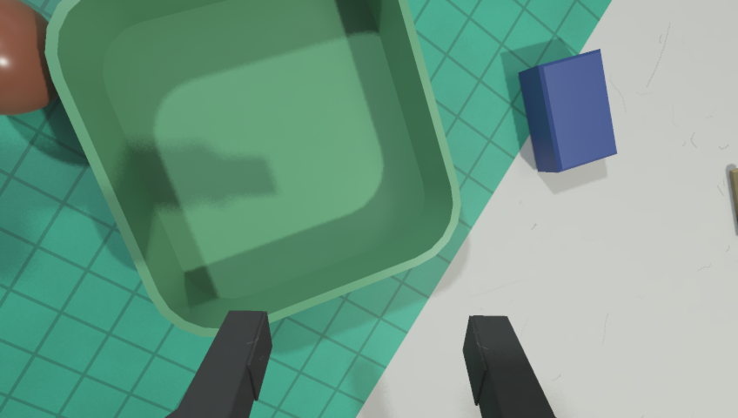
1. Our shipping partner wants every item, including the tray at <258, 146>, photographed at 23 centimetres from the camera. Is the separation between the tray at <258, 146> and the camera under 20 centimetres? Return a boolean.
true
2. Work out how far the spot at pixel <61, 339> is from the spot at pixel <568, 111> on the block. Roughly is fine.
about 24 centimetres
